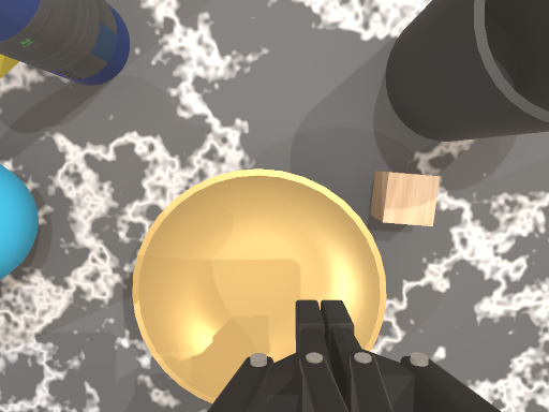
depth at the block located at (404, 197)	170 millimetres
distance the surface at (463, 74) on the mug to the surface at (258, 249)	124 millimetres
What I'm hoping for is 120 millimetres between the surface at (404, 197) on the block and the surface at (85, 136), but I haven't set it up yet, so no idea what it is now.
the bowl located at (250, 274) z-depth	197 millimetres
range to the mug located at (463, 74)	115 millimetres
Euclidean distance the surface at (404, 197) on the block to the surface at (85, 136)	168 millimetres
